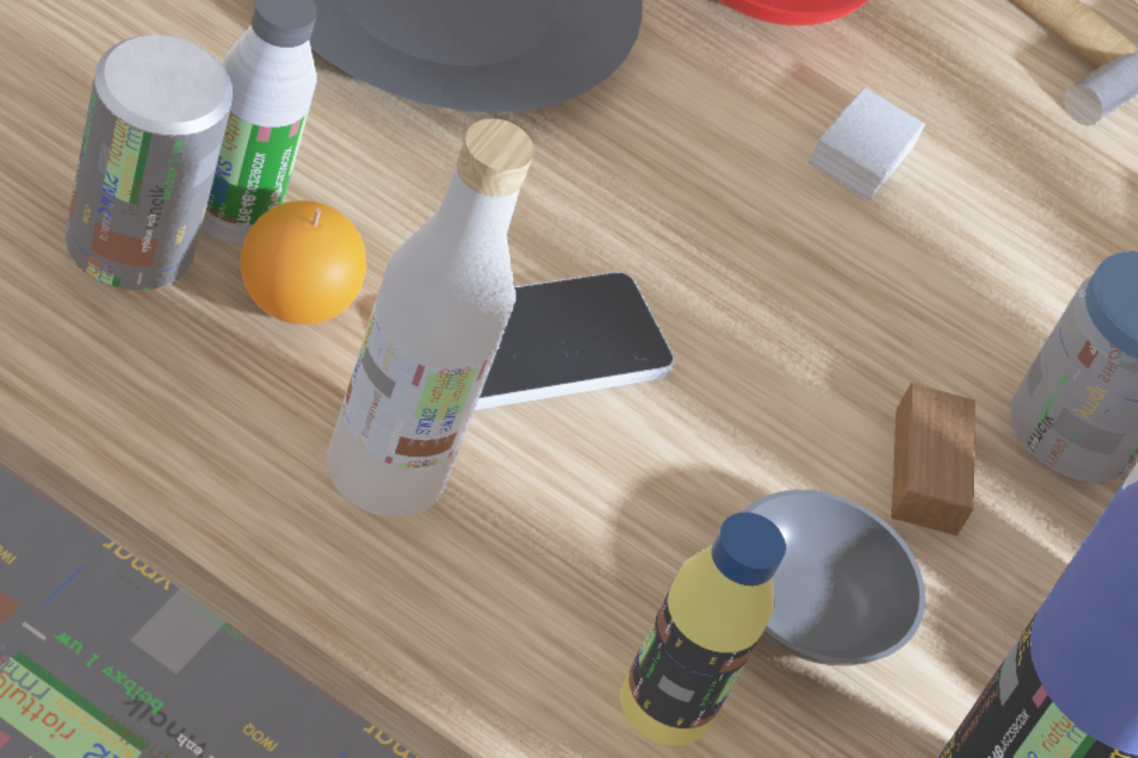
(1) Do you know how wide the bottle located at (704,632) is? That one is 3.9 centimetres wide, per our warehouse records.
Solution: Edge to edge, the bottle located at (704,632) spans 3.9 centimetres.
